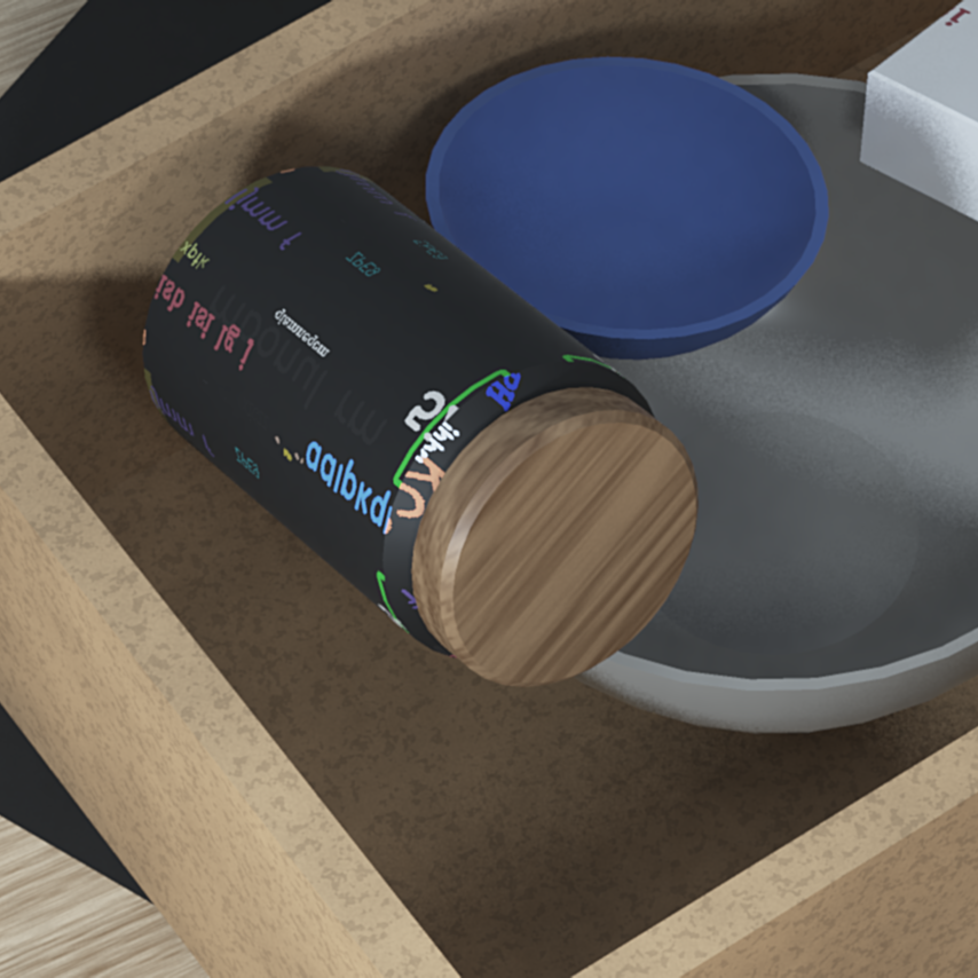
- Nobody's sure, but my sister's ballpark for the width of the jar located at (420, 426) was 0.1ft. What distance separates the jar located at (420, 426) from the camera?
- about 4.3ft
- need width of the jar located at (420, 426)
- about 0.2ft
